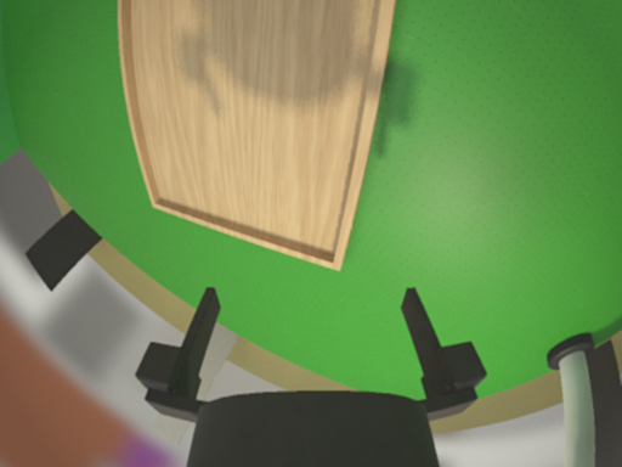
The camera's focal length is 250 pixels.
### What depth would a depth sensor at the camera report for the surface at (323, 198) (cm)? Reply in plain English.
The surface at (323, 198) sits 21.2 cm from the camera.

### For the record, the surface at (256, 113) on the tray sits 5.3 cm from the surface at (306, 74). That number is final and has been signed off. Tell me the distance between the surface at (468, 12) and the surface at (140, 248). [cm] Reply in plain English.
Measured point to point, the surface at (468, 12) and the surface at (140, 248) are 59.9 cm apart.

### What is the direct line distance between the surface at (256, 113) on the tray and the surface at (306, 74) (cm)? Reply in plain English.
A straight line from the surface at (256, 113) on the tray to the surface at (306, 74) would be 5.3 cm long.

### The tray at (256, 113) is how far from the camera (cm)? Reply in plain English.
The z-distance from the camera to the tray at (256, 113) is 18.1 cm.

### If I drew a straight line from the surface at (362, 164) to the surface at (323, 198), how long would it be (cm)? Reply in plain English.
The 3D distance between the surface at (362, 164) and the surface at (323, 198) comes to 5.4 cm.

